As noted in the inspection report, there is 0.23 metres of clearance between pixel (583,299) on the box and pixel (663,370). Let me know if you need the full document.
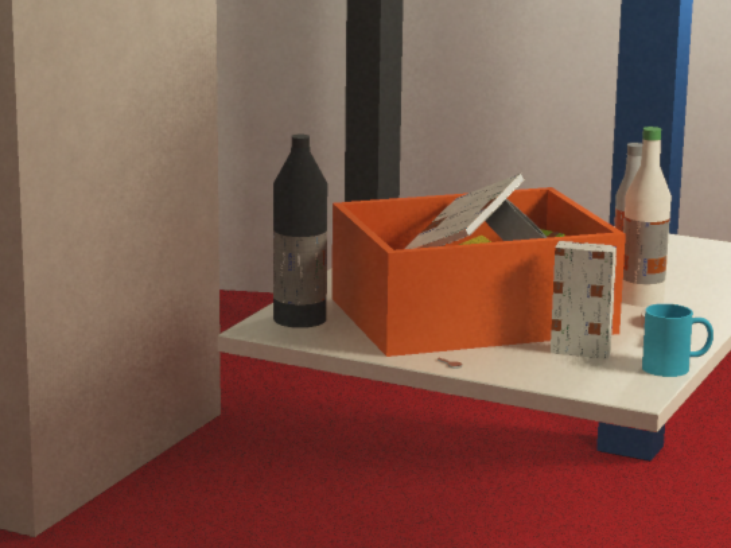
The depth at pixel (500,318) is 4.17 metres.
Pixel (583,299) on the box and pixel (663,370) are 0.23 metres apart.
